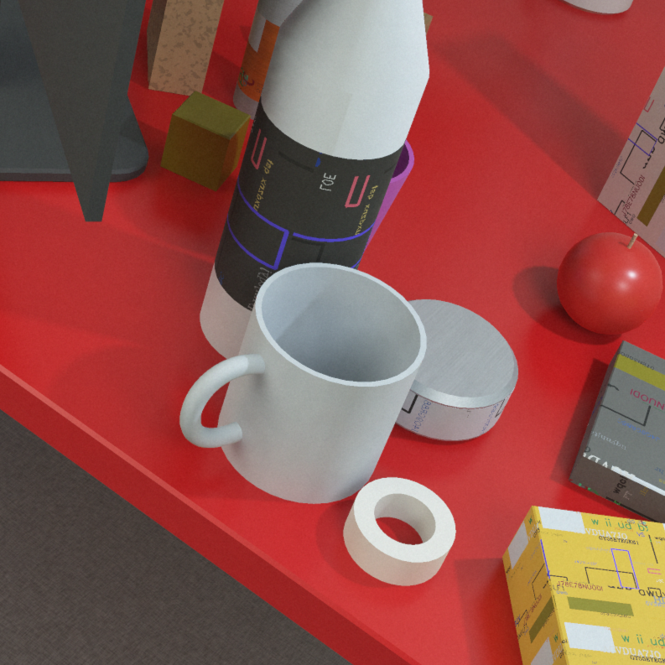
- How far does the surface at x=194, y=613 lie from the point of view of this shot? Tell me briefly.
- Estimated at 155.6 cm.
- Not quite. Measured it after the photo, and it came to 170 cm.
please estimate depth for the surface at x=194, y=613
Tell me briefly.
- 170 cm, as you mentioned.
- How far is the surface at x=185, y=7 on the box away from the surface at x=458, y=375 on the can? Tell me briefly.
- I get 35.1 cm.
